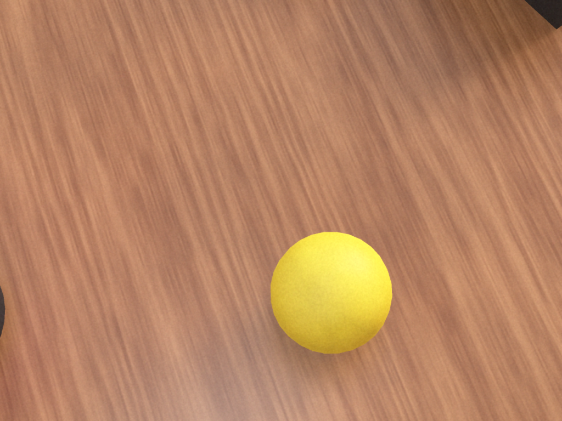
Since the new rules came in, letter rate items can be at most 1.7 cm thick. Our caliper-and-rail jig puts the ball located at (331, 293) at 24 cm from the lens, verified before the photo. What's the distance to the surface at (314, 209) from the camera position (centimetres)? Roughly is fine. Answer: approx. 28 cm
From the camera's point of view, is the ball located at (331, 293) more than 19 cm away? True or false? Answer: true
